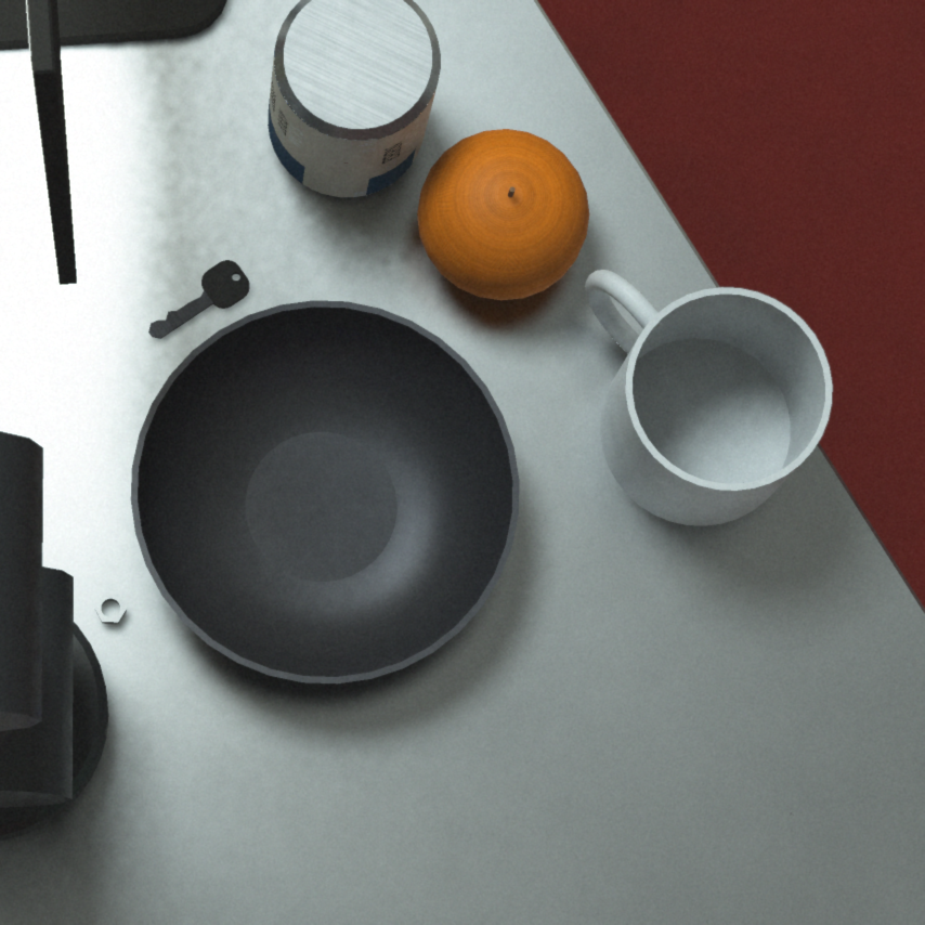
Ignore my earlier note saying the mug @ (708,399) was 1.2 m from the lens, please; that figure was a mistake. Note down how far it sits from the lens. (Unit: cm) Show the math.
Real size ~ 10.5 cm
Edges: (603, 403), (831, 379)
Size in the image = sqrt((831 - 603)**2 + (403 - 379)**2) = 229 px
Focal length ~ 3680 px
Depth = focal length * real size / size in the image = 3680 * 10.5 / 229 = 168.7 cm
